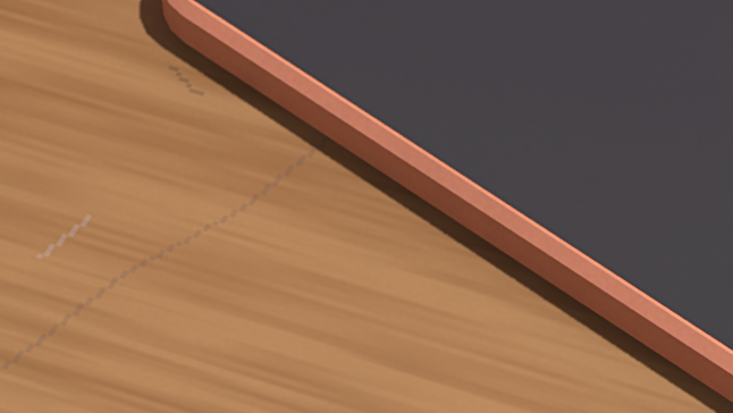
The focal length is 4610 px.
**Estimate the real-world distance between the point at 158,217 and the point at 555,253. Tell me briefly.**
About 0.053 m, straight-line.

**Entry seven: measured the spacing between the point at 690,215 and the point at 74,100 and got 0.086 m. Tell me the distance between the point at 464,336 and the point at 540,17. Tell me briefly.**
Straight line: 0.051 m.

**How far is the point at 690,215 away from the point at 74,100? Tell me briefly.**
0.086 m

